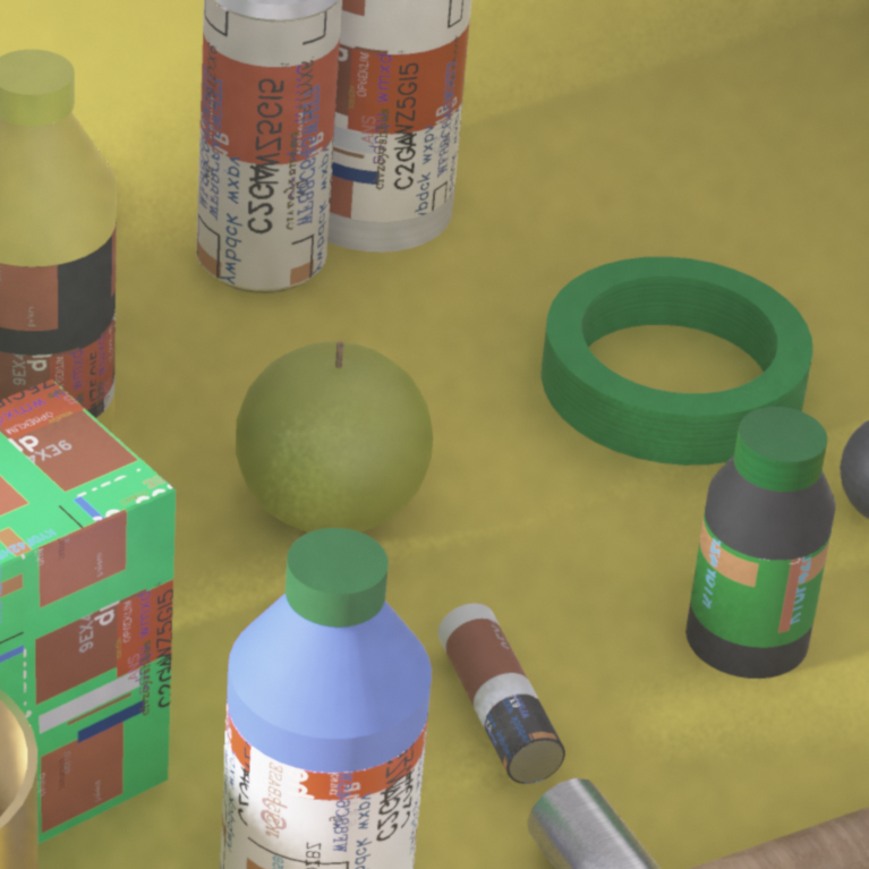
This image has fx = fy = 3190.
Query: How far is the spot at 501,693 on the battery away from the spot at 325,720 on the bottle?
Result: Approximately 147 mm
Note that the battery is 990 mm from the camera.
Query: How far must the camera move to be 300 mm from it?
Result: 690 mm
